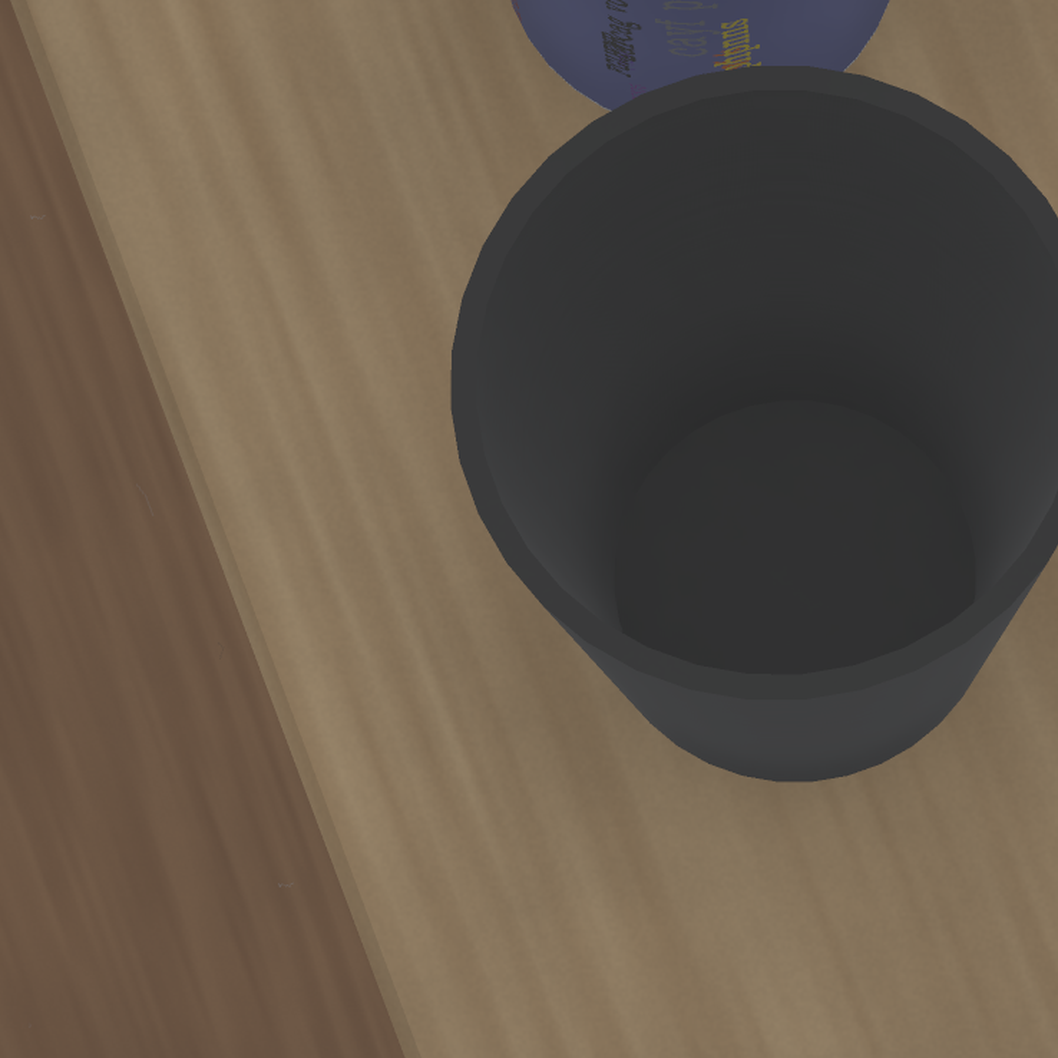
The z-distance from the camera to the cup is 0.906 m.
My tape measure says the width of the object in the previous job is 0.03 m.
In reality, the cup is 0.075 m wide.
